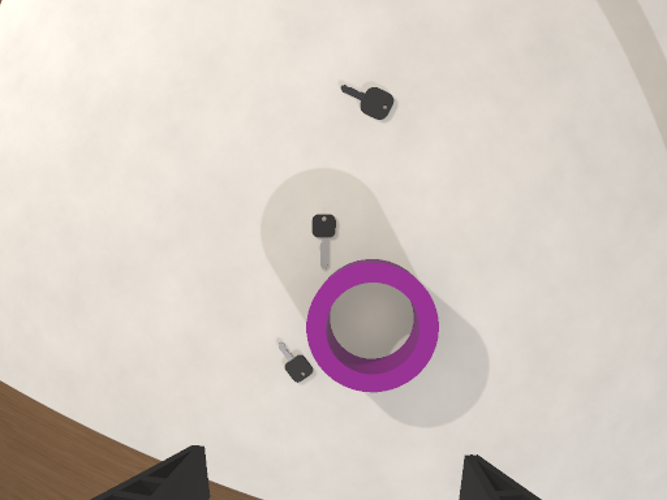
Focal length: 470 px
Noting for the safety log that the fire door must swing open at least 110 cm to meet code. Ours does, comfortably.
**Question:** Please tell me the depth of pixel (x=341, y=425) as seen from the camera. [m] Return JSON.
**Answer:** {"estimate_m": 0.43}

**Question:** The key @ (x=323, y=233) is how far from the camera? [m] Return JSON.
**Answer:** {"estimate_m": 0.42}

